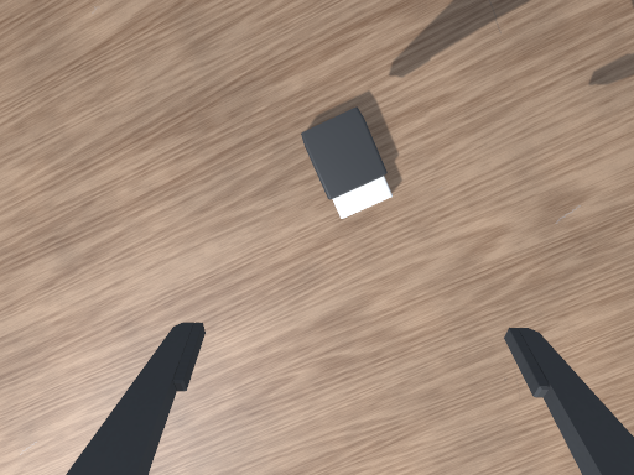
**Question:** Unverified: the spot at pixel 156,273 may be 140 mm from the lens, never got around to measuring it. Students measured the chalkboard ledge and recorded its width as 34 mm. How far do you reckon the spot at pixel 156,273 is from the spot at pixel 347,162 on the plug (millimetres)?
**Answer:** ~117 mm

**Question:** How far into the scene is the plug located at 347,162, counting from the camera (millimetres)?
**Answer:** ~172 mm

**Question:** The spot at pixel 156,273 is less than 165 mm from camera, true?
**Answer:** Nope

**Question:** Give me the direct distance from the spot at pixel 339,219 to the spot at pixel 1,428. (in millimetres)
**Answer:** ~230 mm

